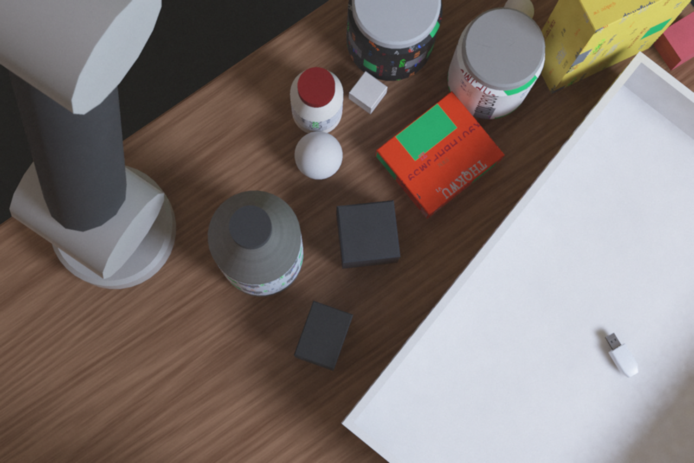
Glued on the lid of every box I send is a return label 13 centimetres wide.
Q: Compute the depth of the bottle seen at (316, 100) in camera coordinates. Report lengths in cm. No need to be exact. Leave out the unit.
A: 106
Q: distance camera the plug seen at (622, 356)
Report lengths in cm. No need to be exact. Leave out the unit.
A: 111
